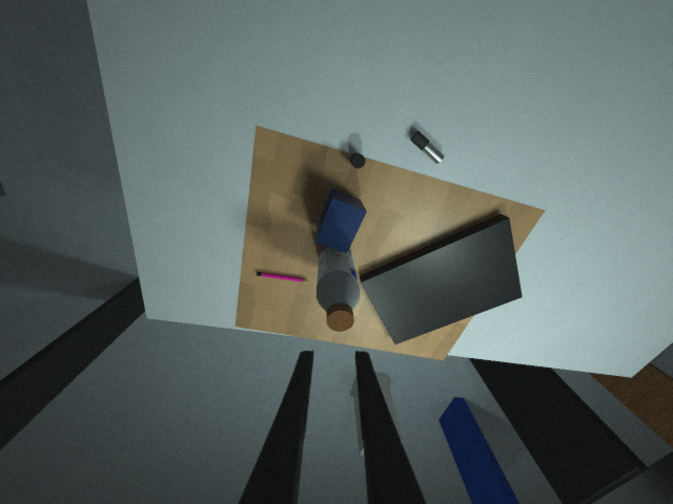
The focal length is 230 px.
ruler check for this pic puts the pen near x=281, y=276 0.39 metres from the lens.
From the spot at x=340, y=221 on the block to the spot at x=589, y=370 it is 0.72 metres.
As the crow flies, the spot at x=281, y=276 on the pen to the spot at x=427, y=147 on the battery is 0.29 metres.
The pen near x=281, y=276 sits 0.39 metres from the camera.
